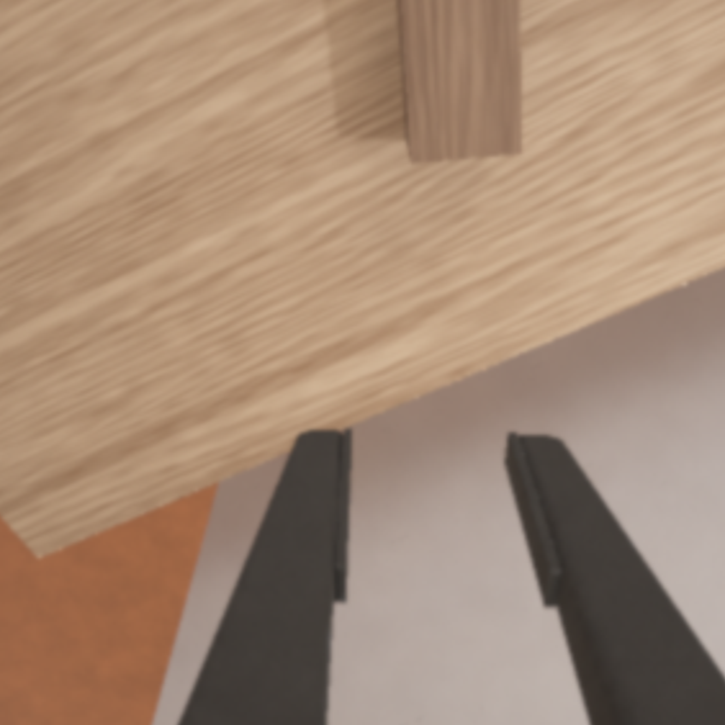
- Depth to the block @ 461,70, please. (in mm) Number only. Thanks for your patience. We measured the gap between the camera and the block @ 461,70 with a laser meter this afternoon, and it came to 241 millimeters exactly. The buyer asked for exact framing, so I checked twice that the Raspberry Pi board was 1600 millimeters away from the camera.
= 241
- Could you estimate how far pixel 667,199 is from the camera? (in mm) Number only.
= 302
